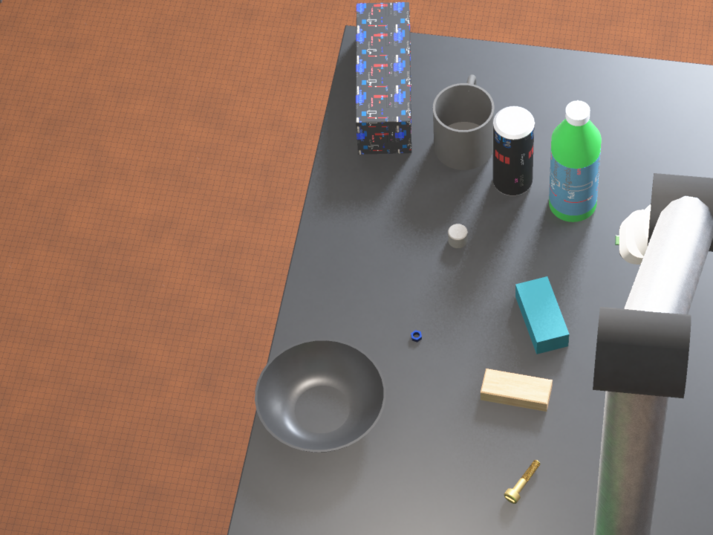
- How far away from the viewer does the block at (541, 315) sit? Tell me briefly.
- Roughly 9.7ft.
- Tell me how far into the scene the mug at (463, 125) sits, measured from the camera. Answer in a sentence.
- It's roughly 10.4ft from the lens.
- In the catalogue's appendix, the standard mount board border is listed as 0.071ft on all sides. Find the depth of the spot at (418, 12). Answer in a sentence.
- The depth is 14.5ft.
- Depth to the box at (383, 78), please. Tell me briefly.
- About 10.2ft from the camera.
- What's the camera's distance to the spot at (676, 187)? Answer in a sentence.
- I'd say 7.9ft.
